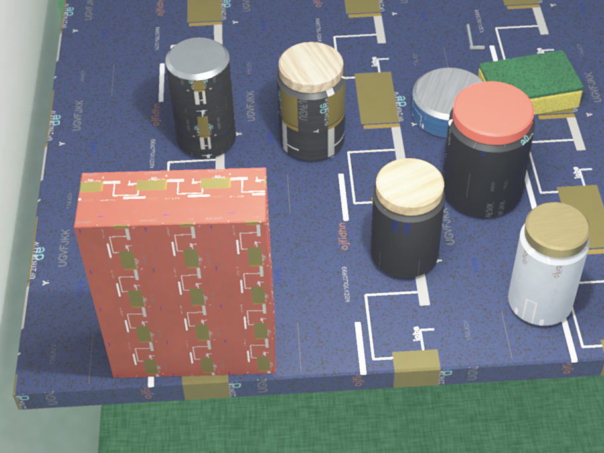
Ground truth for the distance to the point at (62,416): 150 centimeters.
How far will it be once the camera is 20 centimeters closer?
It works out to 130 centimeters.
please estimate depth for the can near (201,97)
The can near (201,97) has a depth from the camera of 116.7 centimeters.
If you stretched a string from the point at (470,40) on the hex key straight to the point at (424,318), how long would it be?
As the crow flies, the point at (470,40) on the hex key to the point at (424,318) is 42.4 centimeters.
